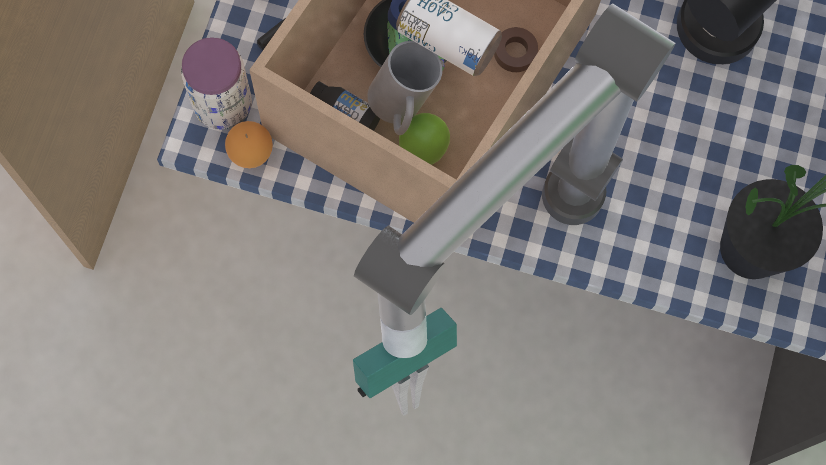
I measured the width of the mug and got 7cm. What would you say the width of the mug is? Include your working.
Physical size ≈ 7.0 cm (given)
There's nothing to calculate: the width is 7.0 cm.
